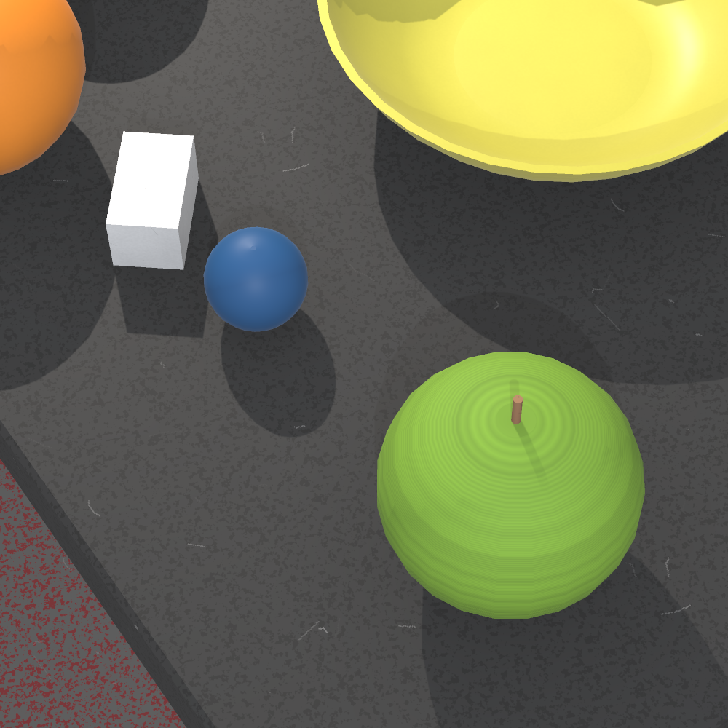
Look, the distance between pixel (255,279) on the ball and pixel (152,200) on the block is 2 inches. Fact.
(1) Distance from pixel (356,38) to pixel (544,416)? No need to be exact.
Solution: 7 inches.
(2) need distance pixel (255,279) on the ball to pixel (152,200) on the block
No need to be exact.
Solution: 2 inches.
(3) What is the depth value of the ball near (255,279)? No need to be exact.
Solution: 26 inches.
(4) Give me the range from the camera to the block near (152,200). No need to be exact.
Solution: 27 inches.
